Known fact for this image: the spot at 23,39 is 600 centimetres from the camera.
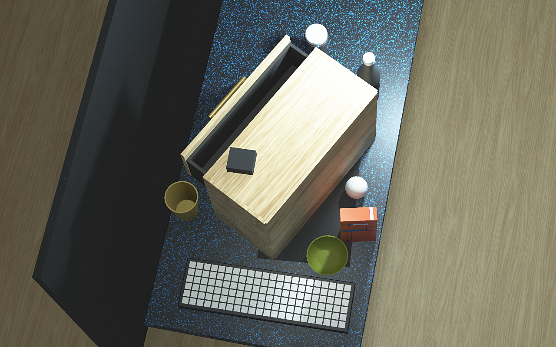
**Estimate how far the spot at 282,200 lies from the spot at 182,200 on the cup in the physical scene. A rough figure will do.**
58 centimetres

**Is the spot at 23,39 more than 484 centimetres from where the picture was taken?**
yes

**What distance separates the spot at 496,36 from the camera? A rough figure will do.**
586 centimetres

